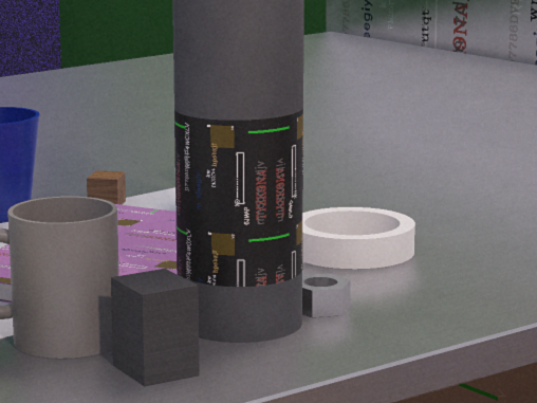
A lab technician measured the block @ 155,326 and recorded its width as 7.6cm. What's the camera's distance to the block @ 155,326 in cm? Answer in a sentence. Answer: It's 143.1 cm away.
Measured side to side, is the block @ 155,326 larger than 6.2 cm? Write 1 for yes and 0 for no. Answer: 1
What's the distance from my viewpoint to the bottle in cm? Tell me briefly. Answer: 148.6 cm.
